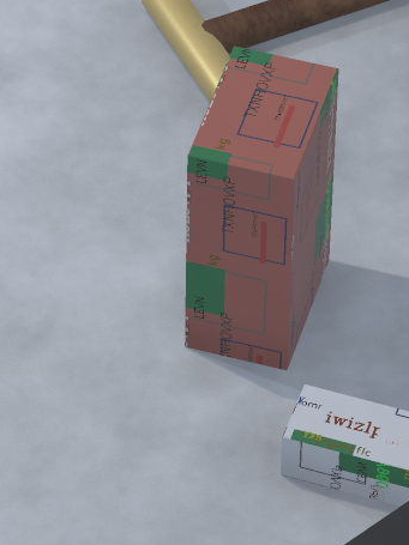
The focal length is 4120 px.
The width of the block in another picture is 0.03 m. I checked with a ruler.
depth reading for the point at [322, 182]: 2.43 m
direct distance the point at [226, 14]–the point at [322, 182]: 0.24 m
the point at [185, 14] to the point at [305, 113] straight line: 0.28 m
